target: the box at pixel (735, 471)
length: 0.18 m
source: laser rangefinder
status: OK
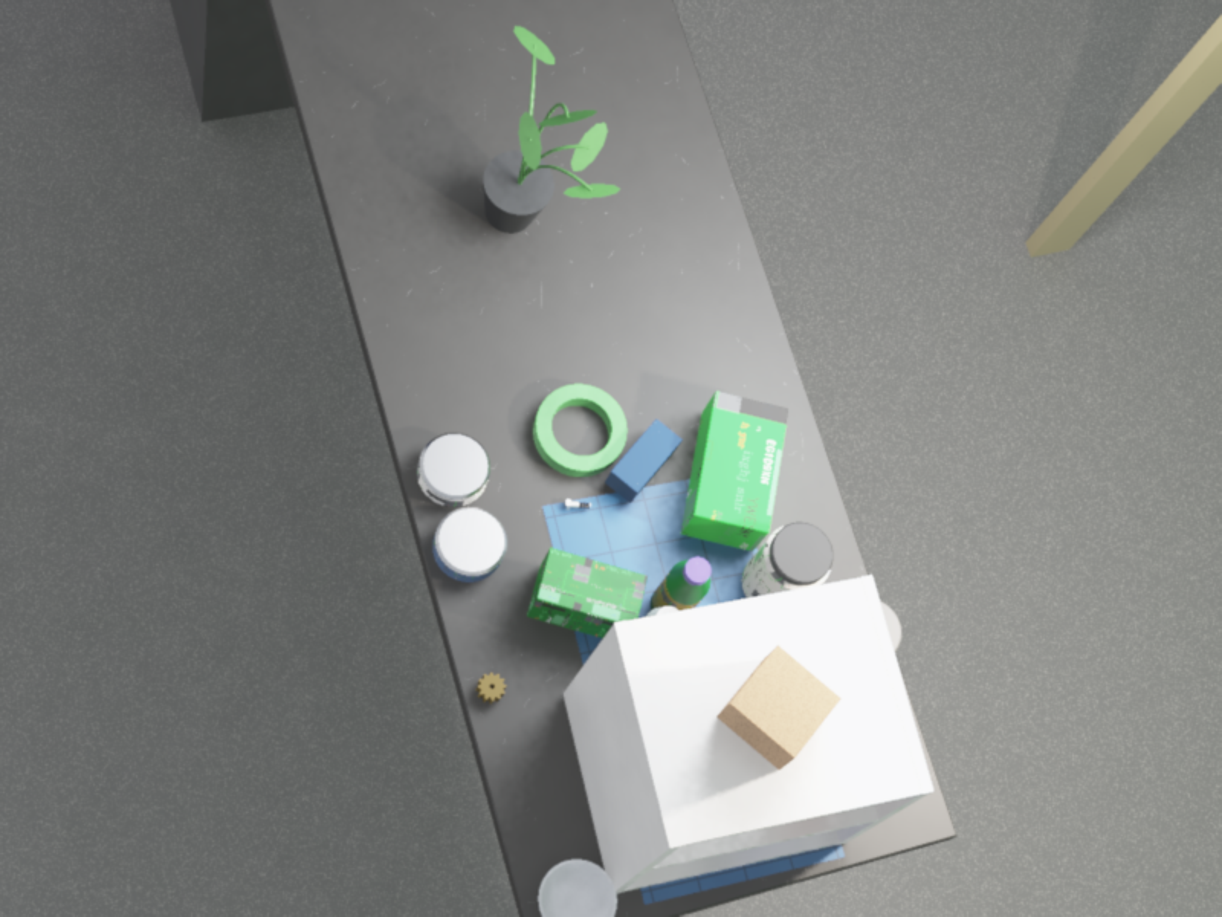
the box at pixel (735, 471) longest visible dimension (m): 0.18
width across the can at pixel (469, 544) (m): 0.09
